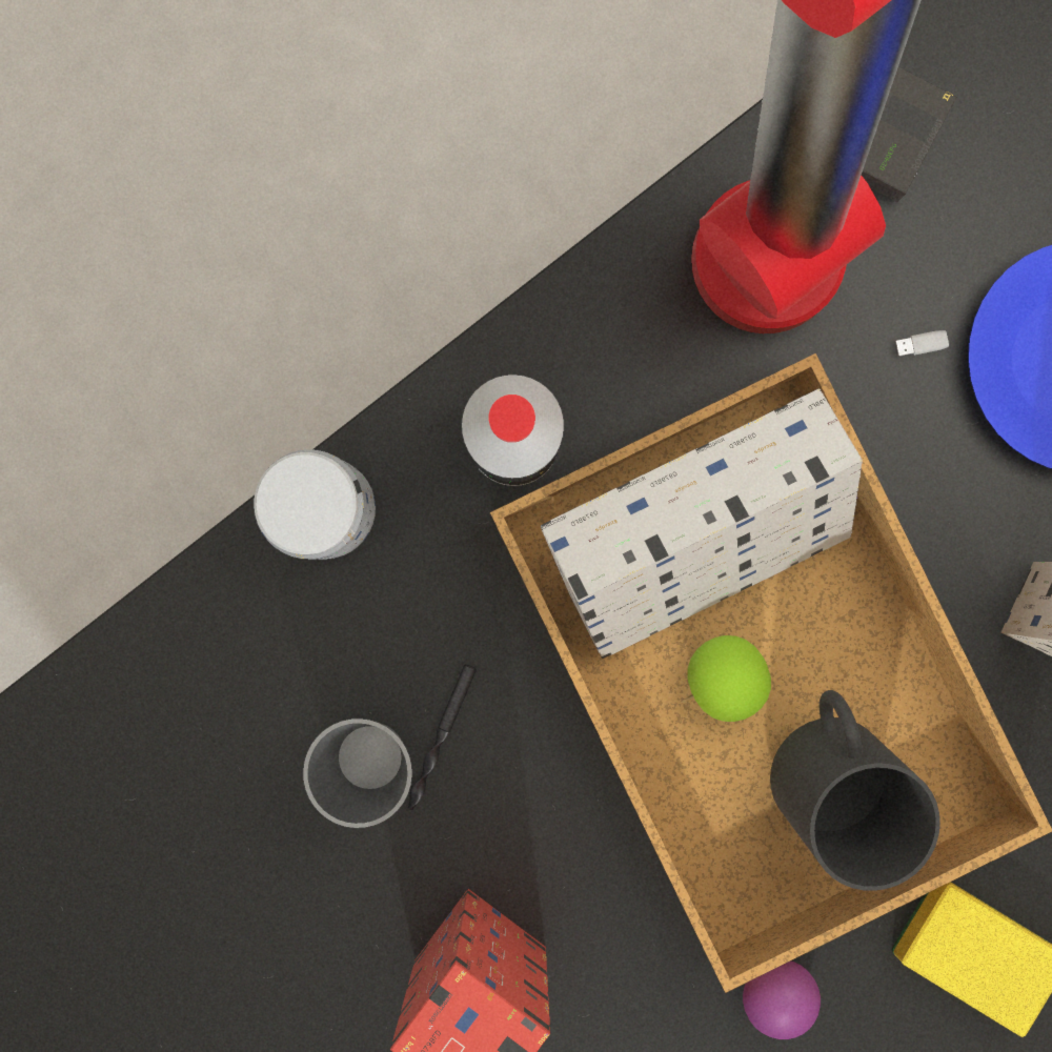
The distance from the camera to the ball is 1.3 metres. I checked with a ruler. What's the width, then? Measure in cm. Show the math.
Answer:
Depth = 130.0 cm (given)
Edge pixels: (750, 1020), (816, 987)
Span in the image = sqrt((816 - 750)^2 + (1020 - 987)^2) = 74 px
Focal length ≈ 1540 px
Real span = depth * span in the image / focal length = 130.0 * 74 / 1540 = 6.2 cm
